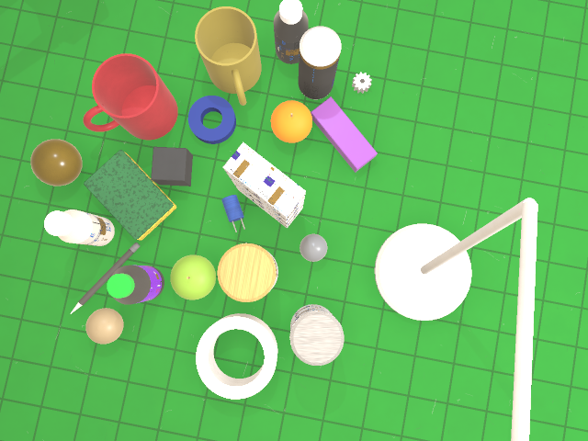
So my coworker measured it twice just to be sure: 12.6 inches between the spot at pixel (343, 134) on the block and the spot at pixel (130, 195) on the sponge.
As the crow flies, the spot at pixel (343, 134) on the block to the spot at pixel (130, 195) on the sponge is 12.6 inches.
